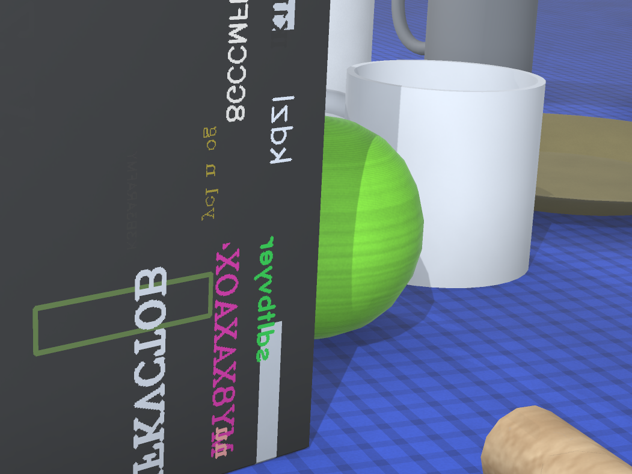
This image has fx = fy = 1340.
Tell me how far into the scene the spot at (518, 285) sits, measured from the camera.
The spot at (518, 285) is at a depth of 531 millimetres.
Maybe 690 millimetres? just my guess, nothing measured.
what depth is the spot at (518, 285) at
Seen from the camera, the spot at (518, 285) lies at a depth of 531 millimetres.
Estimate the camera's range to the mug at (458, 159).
The z-distance from the camera to the mug at (458, 159) is 510 millimetres.
